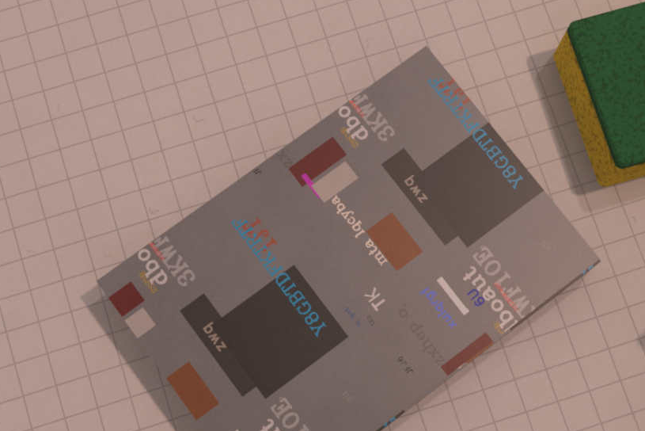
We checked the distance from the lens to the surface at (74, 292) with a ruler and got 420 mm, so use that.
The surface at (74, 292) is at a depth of 420 mm.
